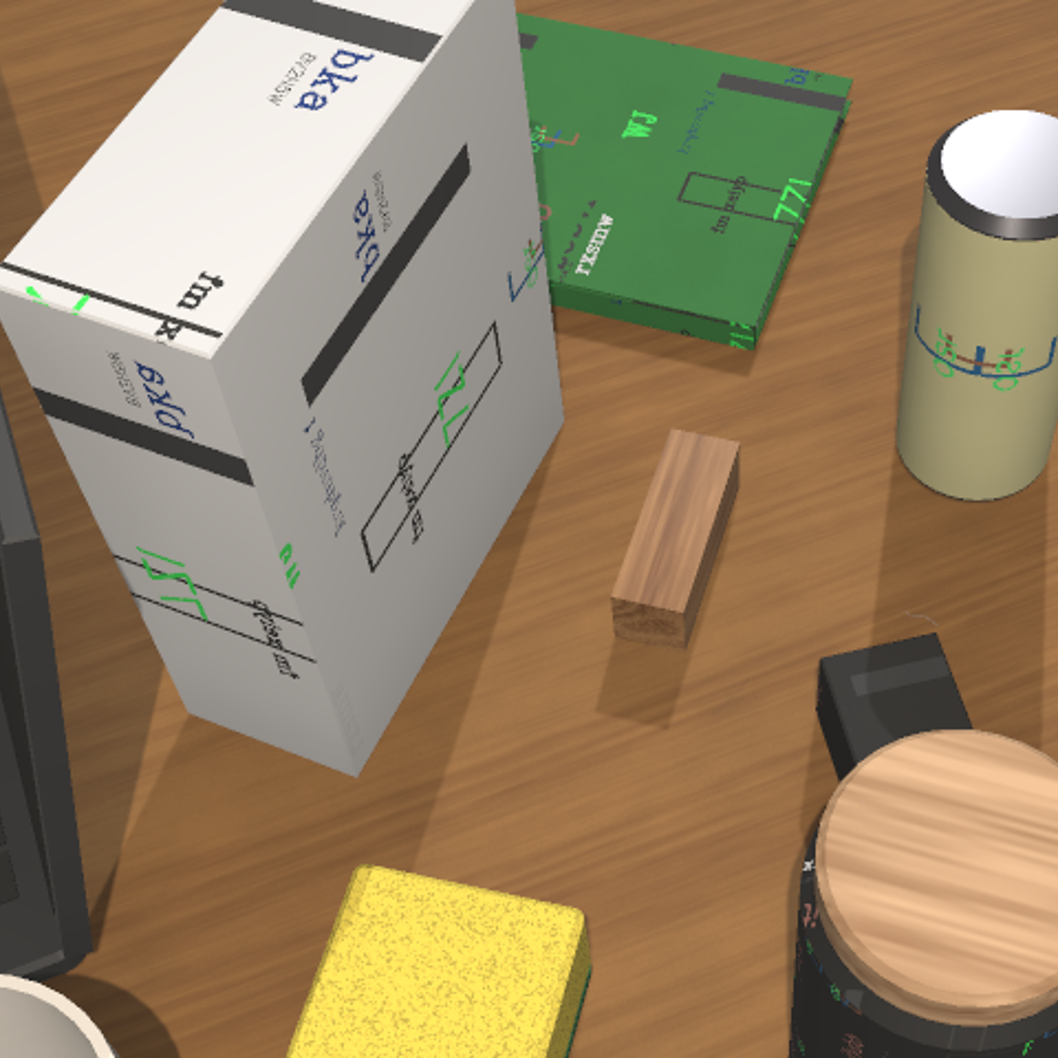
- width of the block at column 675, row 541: 0.027 metres.
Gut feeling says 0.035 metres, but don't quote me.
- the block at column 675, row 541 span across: 0.027 metres.
